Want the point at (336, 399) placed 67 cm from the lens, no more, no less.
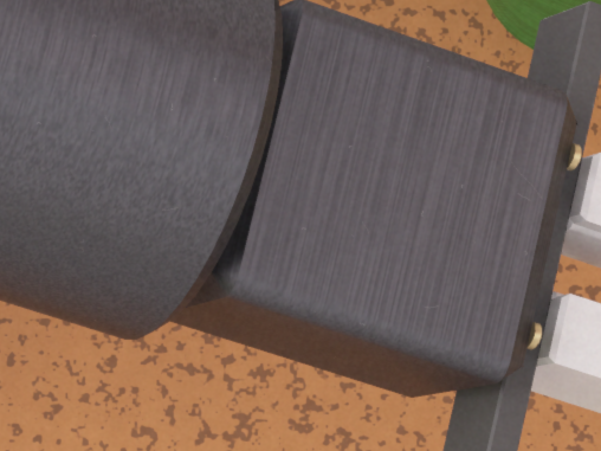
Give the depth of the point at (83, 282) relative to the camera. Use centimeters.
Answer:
57.9 cm
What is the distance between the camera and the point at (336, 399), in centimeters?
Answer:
86.5 cm
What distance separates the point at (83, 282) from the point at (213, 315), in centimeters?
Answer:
3.4 cm
